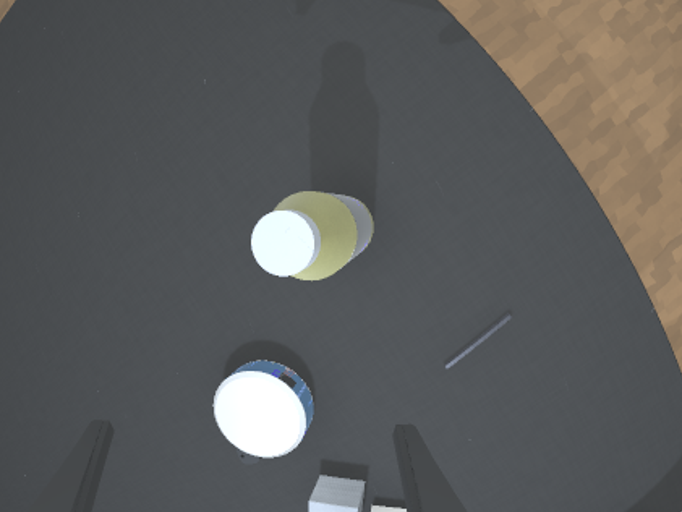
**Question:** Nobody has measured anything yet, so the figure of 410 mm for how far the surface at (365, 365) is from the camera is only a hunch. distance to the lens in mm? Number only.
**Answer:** 357

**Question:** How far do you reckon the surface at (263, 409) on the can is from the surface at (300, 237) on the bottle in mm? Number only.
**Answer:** 207

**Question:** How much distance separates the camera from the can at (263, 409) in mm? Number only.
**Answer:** 341

